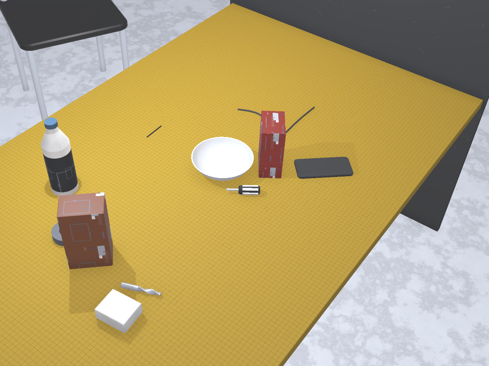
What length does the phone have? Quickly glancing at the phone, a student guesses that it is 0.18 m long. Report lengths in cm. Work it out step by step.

Depth ≈ 170.1 cm
Opposite edges: (295, 169), (350, 166)
Size in pixels = sqrt((350 - 295)^2 + (169 - 166)^2) = 55 px
Focal length ≈ 620 px
Physical size = depth * size in pixels / focal length = 170.1 * 55 / 620 = 15.1 cm
